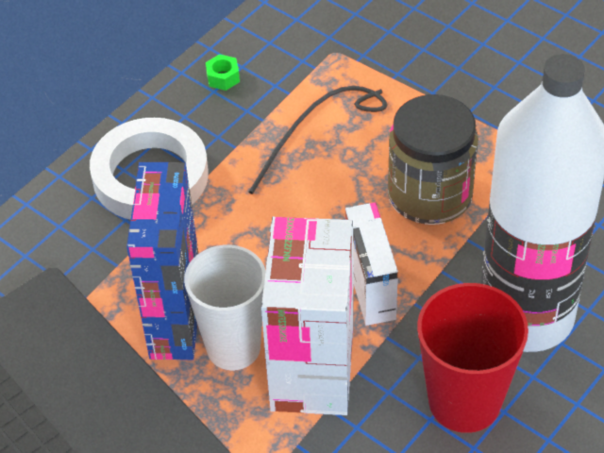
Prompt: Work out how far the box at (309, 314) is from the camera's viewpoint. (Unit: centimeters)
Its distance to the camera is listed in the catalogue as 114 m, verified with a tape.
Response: 114 m can't be right. It looks like about 114 cm.

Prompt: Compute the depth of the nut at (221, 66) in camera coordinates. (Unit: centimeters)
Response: 151 cm.

